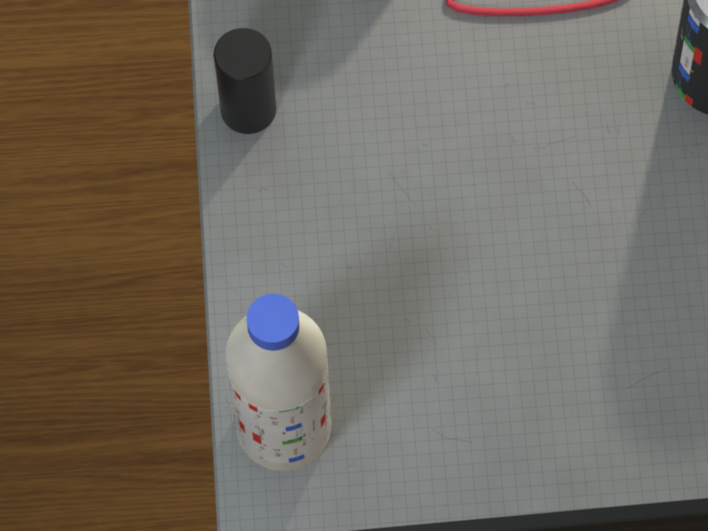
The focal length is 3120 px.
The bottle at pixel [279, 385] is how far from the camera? 1.81 meters
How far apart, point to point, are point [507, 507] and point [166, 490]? 1.01 meters
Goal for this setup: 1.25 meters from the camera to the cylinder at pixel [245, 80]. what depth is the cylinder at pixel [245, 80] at 1.95 meters
